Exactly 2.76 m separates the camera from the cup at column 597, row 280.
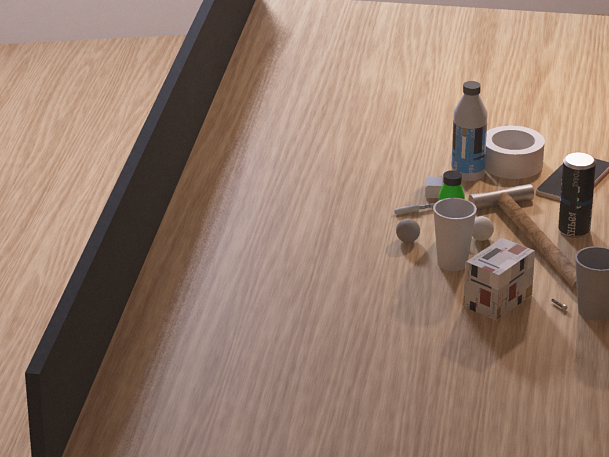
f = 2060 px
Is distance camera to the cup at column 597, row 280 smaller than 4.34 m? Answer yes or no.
Yes.
